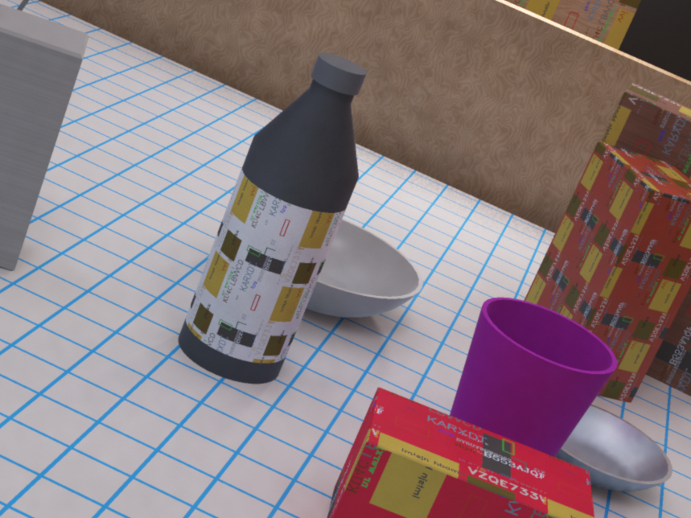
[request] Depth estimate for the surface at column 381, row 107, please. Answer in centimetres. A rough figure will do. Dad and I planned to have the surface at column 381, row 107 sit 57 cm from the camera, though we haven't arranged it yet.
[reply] 146 cm
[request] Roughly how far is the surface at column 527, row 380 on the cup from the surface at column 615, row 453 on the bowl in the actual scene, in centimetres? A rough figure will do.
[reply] 18 cm
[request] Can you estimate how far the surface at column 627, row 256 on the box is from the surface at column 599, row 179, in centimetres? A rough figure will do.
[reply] 7 cm
